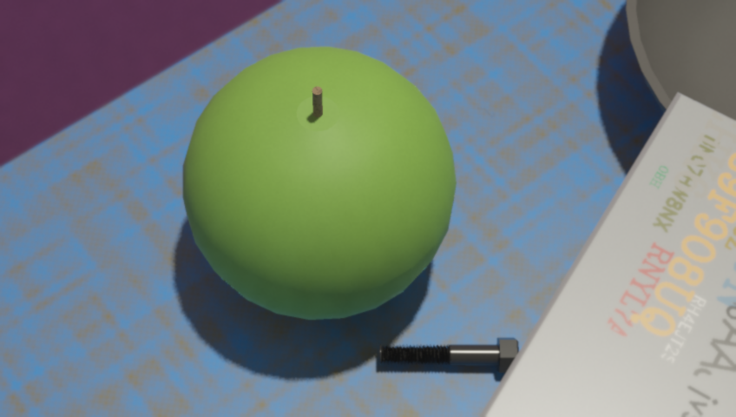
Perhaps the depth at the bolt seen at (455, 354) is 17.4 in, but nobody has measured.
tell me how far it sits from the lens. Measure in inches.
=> 14.2 in
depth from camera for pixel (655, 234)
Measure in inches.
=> 7.2 in
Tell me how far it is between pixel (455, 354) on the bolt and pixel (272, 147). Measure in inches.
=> 3.3 in
